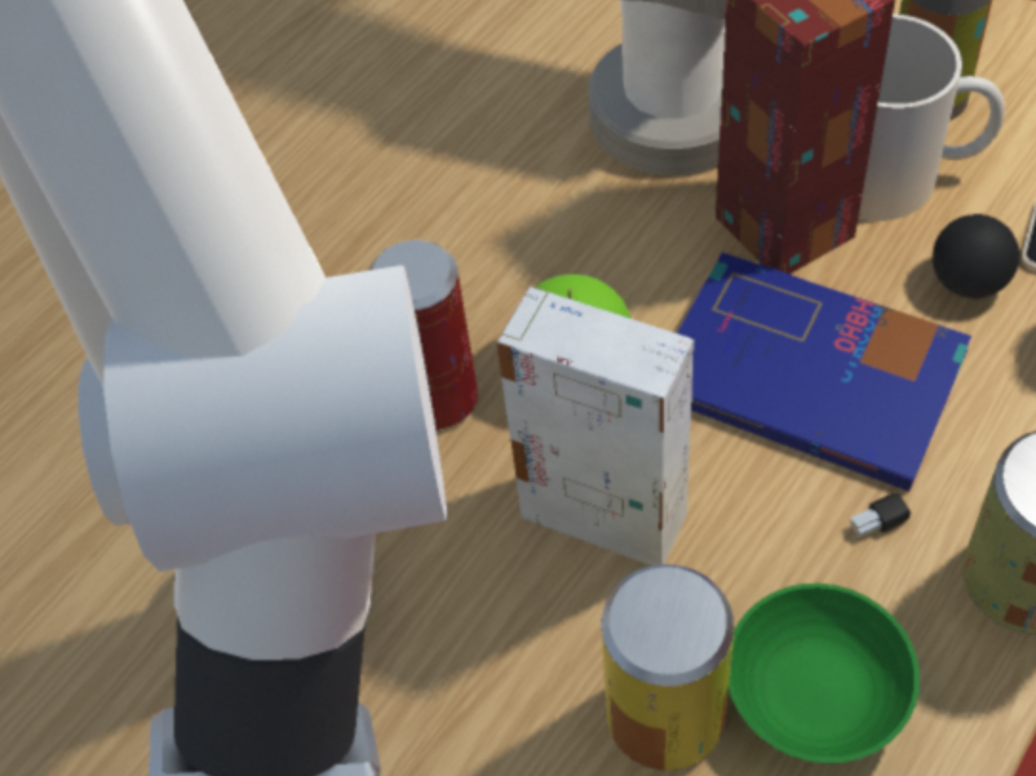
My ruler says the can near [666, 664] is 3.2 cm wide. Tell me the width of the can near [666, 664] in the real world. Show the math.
Real size = 3.2 cm, as given
There's nothing to calculate: the width is 3.2 cm.
